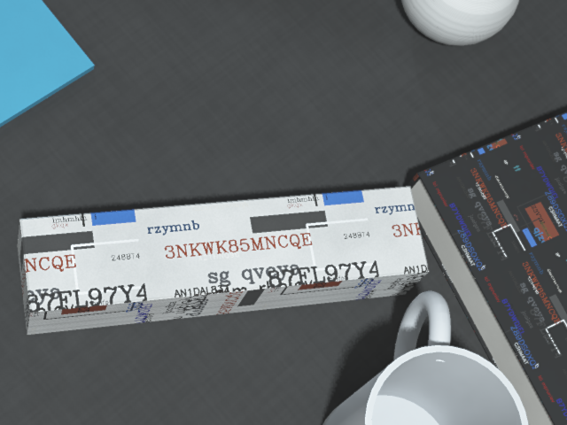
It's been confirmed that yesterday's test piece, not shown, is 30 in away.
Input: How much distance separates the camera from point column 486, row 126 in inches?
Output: about 28 in
